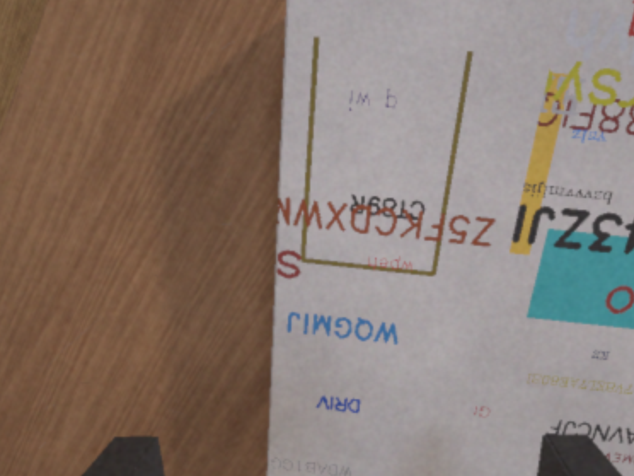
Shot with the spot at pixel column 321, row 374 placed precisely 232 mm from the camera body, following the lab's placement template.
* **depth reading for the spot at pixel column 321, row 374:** 232 mm
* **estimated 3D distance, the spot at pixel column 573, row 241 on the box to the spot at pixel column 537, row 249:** 15 mm
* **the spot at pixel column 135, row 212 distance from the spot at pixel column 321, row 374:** 149 mm
